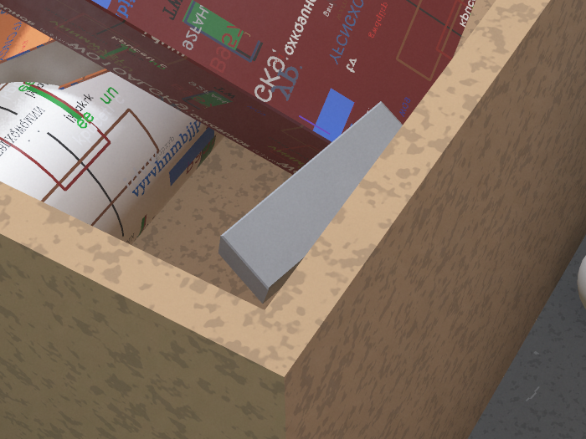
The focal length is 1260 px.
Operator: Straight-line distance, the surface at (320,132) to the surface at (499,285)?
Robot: approximately 3 in
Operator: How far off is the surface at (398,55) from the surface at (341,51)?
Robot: approximately 1 in
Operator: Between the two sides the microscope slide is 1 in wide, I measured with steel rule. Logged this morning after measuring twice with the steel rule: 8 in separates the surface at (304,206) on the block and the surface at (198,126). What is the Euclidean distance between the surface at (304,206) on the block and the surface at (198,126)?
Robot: 8 in
